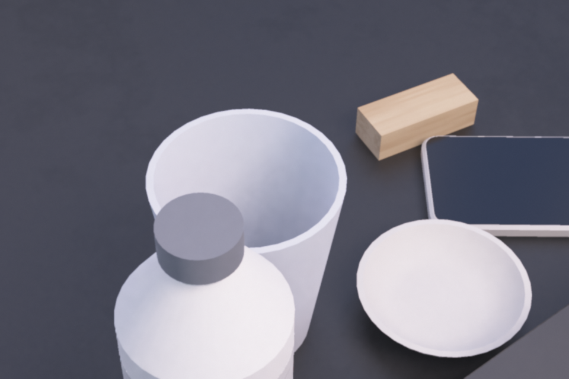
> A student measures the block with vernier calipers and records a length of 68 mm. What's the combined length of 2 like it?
Going by the figure you gave, it's 136 mm.
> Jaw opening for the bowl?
The width of the bowl is 82 mm.
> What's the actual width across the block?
The block measures 30 mm across.
